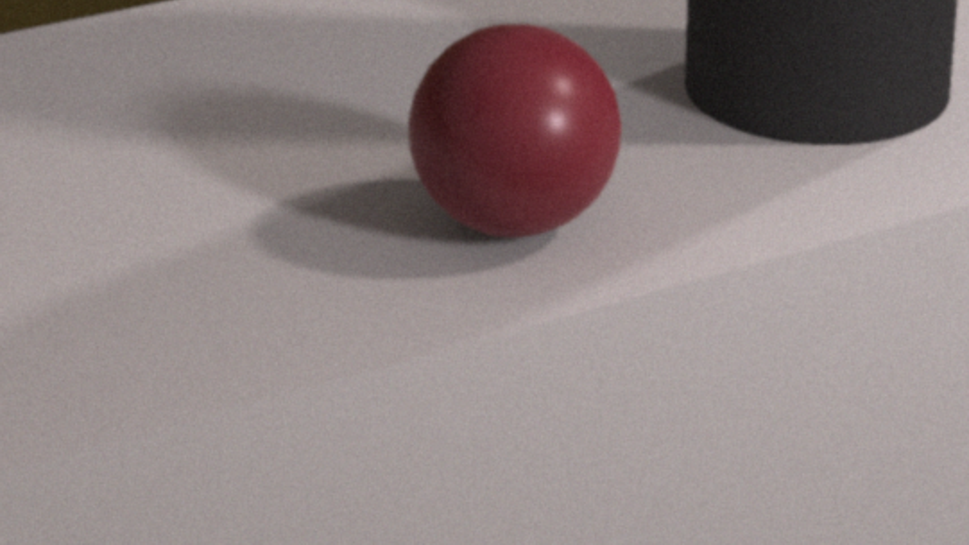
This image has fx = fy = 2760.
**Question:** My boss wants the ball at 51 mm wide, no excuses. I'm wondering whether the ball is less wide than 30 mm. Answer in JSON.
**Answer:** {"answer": false}

